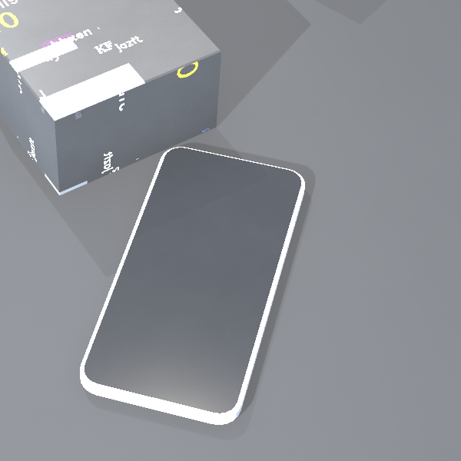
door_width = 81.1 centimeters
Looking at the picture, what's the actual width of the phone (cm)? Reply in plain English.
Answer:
Edge to edge, the phone spans 7.6 centimeters.
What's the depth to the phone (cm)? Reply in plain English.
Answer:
The phone is at a depth of 64.2 centimeters.
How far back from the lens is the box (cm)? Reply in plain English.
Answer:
The z-distance from the camera to the box is 66.1 centimeters.
